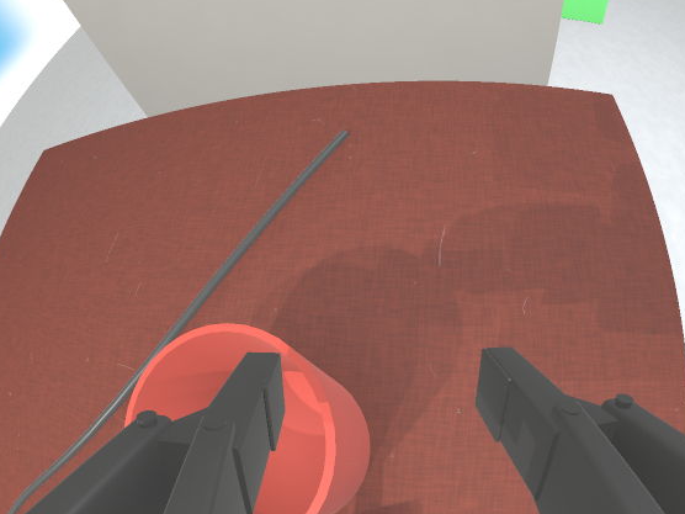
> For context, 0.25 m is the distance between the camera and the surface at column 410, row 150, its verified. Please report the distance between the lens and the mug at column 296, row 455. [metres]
The range from the camera to the mug at column 296, row 455 is 0.172 m.
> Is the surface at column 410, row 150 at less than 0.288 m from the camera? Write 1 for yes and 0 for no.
1
